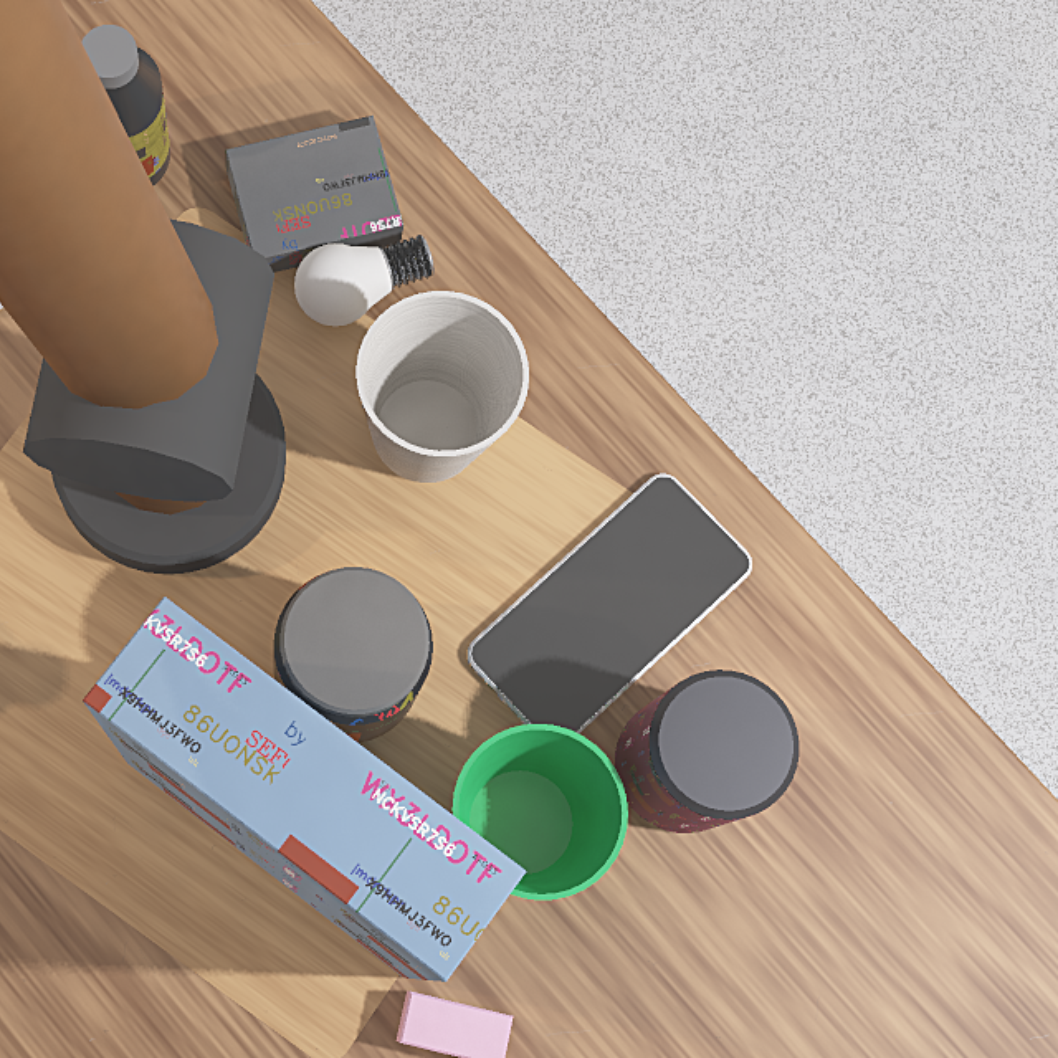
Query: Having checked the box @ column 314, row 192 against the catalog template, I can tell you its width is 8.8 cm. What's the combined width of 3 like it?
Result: 26.4 cm
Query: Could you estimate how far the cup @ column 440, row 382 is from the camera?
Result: 112.1 cm
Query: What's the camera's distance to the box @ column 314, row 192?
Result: 111.9 cm
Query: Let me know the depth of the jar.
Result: 98 cm
